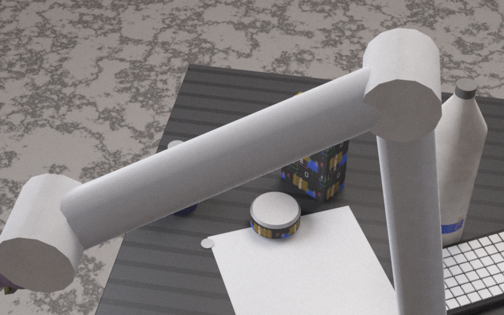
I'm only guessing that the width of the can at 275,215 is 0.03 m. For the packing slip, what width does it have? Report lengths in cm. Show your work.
Distance from the camera ≈ 146.5 cm
Edges: (250, 215), (300, 215)
Apparent size = 300 - 250 = 50 px
Focal length ≈ 880 px
True size = distance from the camera * apparent size / focal length = 146.5 * 50 / 880 = 8.3 cm
